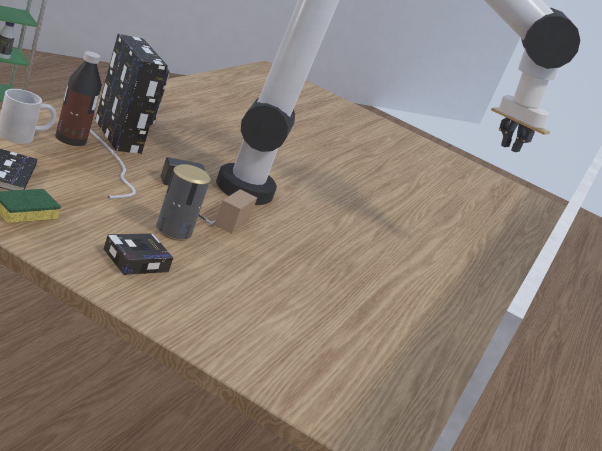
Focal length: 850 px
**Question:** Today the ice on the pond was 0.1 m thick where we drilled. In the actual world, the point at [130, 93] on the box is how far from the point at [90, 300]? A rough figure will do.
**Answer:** It comes to 0.6 m.

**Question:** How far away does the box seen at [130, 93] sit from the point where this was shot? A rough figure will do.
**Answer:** It's about 1.7 m away.

